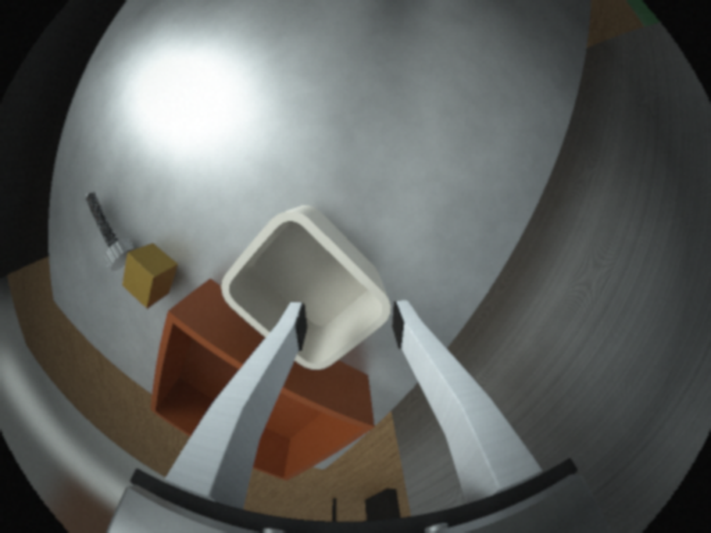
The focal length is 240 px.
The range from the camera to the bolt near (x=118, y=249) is 6.5 inches.
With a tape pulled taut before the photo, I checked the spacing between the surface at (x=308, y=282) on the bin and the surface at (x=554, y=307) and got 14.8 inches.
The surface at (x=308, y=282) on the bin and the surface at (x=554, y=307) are 14.8 inches apart.
